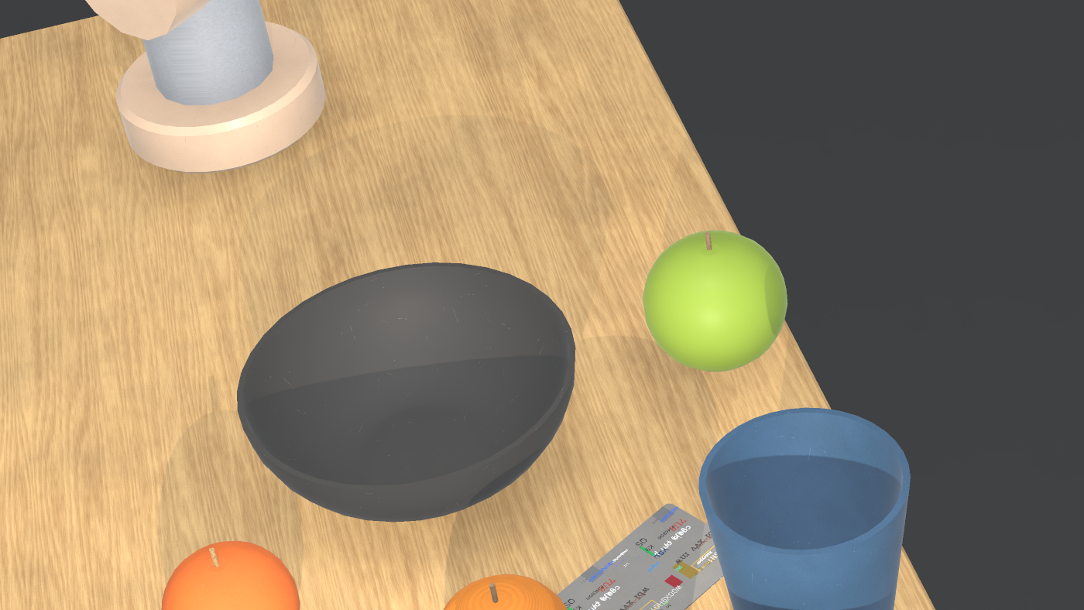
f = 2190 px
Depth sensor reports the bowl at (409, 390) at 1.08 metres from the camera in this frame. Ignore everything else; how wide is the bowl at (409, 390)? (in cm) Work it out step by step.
Distance from the camera ≈ 108.0 cm (given)
Edges: (249, 441), (573, 344)
Size in pixels = √((573 - 249)² + (441 - 344)²) = 338 px
Physical size = distance from the camera × size in pixels / focal length = 108.0 × 338 / 2190 = 16.7 cm
